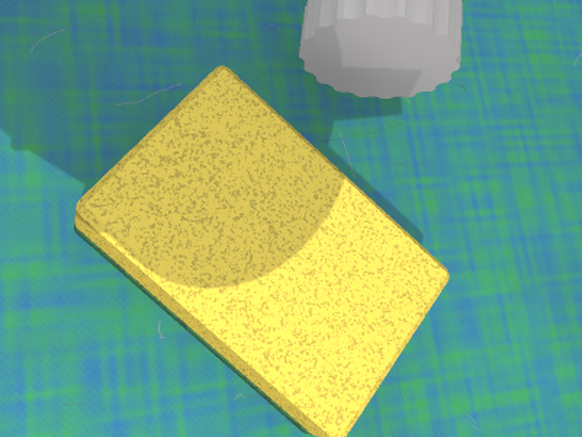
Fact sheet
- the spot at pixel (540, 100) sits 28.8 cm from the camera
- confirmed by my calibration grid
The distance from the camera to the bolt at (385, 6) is 20.5 cm.
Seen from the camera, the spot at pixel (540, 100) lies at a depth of 28.8 cm.
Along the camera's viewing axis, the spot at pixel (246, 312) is 19.1 cm out.
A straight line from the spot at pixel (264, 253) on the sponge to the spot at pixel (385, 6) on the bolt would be 8.7 cm long.
